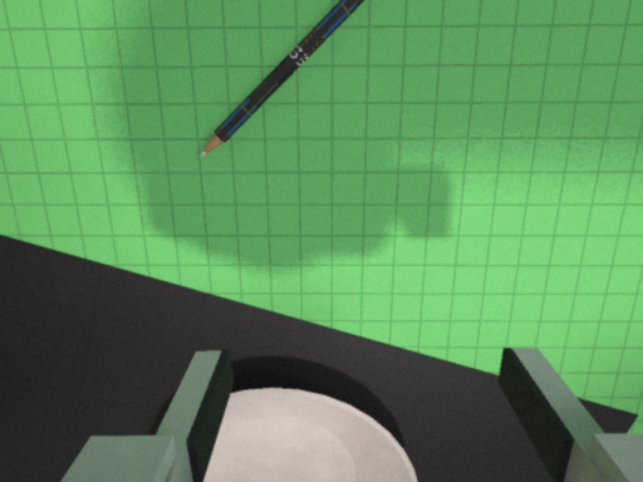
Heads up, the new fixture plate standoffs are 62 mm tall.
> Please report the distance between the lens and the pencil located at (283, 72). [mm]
186 mm
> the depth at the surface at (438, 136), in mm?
199 mm
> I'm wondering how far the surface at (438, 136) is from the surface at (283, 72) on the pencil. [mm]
78 mm
